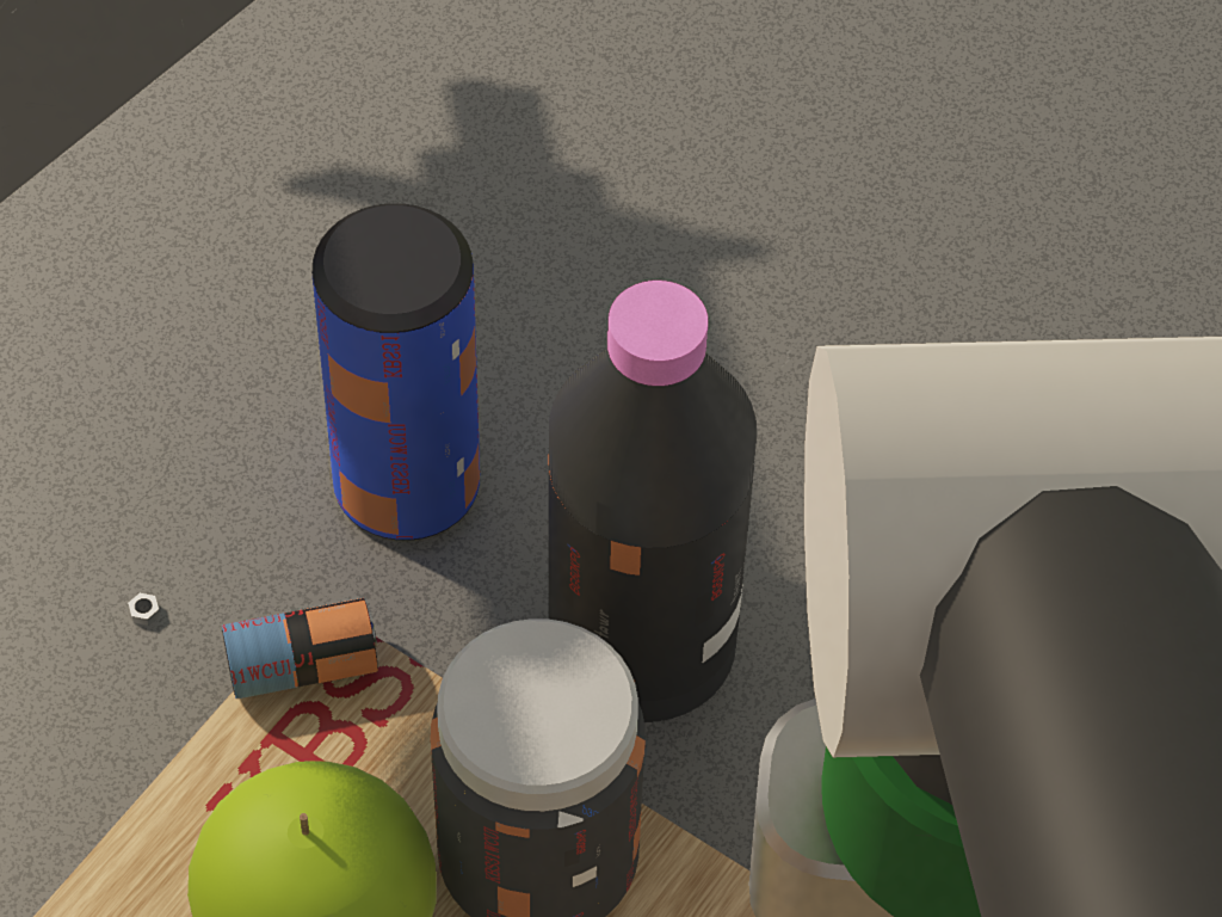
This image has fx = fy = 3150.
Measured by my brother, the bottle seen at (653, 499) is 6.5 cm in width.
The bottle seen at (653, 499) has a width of 6.5 cm.
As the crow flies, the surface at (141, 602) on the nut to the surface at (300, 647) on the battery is 7.2 cm.
